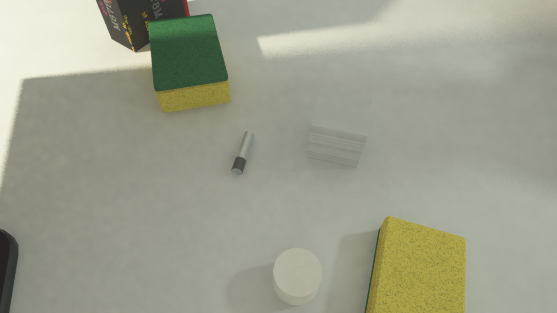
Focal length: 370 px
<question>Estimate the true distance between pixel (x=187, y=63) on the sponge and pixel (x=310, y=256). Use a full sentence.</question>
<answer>Measured point to point, pixel (x=187, y=63) on the sponge and pixel (x=310, y=256) are 222 millimetres apart.</answer>
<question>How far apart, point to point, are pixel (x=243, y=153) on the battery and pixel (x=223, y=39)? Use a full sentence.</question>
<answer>The 3D distance between pixel (x=243, y=153) on the battery and pixel (x=223, y=39) comes to 181 millimetres.</answer>
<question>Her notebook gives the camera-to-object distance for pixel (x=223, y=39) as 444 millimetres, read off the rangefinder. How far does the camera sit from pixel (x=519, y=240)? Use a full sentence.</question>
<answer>The scene depth at pixel (x=519, y=240) is 300 millimetres.</answer>
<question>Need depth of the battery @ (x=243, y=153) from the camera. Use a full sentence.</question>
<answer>Seen from the camera, the battery @ (x=243, y=153) lies at a depth of 332 millimetres.</answer>
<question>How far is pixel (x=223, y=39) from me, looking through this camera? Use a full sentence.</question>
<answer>The distance between the lens and pixel (x=223, y=39) is 444 millimetres.</answer>
